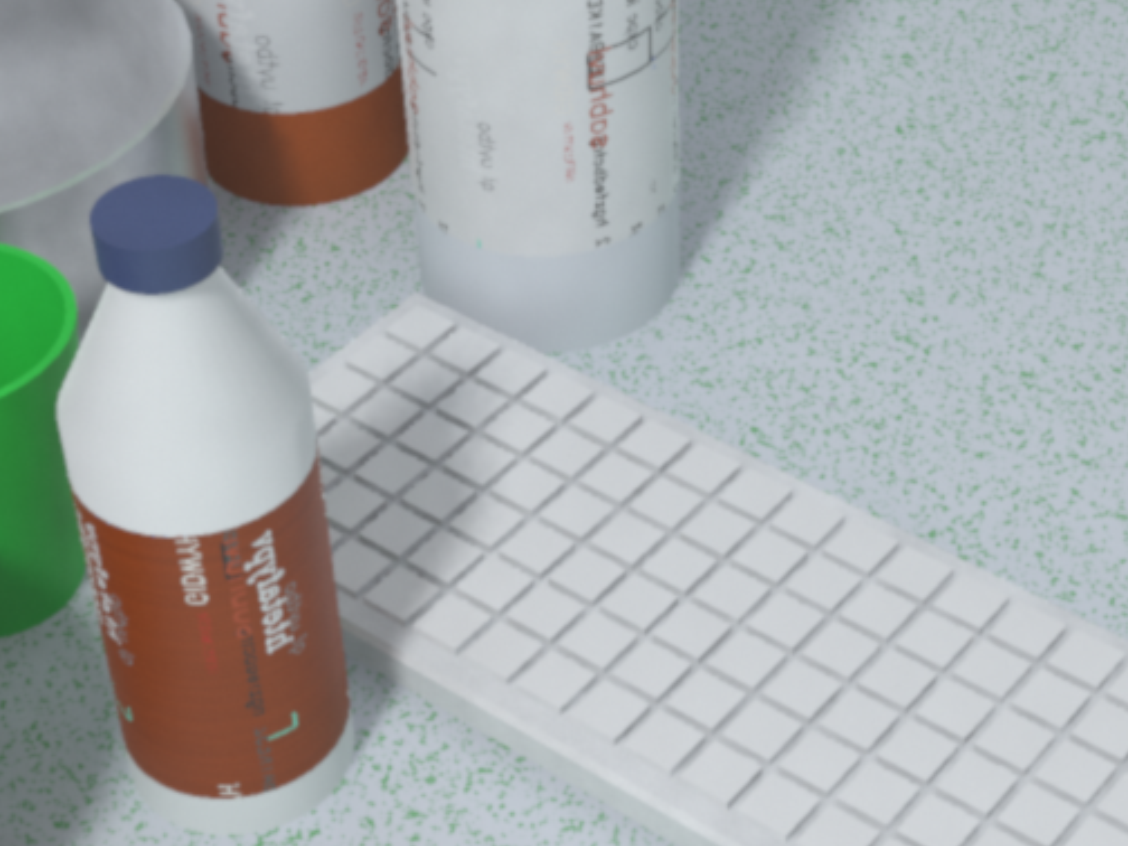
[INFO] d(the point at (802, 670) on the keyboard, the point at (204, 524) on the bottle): 18.4 cm
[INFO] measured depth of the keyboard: 75.9 cm
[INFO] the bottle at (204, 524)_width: 6.1 cm
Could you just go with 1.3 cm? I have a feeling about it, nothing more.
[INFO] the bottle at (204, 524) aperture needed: 6.1 cm
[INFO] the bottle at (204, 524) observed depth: 66.5 cm
